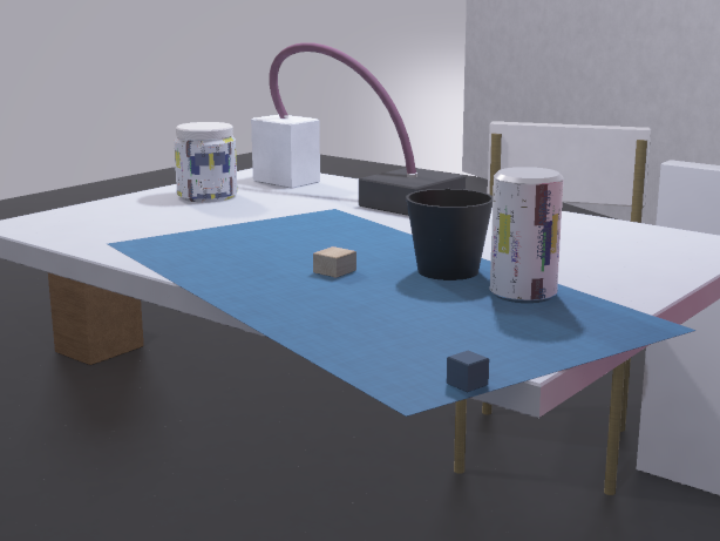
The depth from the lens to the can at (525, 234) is 963 mm.
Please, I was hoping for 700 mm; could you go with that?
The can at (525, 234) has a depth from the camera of 963 mm.
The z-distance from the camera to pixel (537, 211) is 957 mm.
